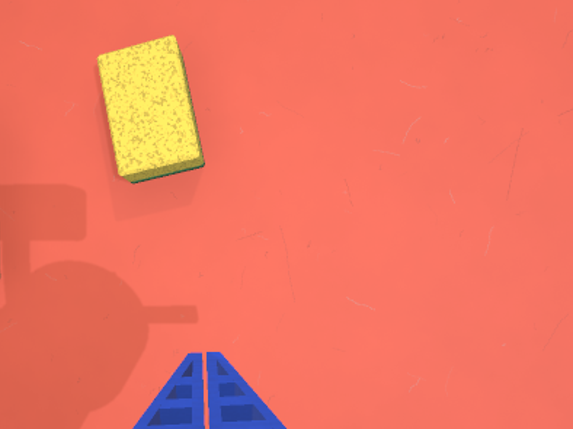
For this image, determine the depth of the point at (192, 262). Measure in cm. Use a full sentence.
The point at (192, 262) is at a depth of 31 centimeters.
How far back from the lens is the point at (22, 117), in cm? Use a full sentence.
The depth of the point at (22, 117) is 32 centimeters.
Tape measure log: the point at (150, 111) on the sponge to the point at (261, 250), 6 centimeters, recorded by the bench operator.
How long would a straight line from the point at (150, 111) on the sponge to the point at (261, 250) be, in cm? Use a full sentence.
Going straight from the point at (150, 111) on the sponge to the point at (261, 250) covers 6 centimeters.
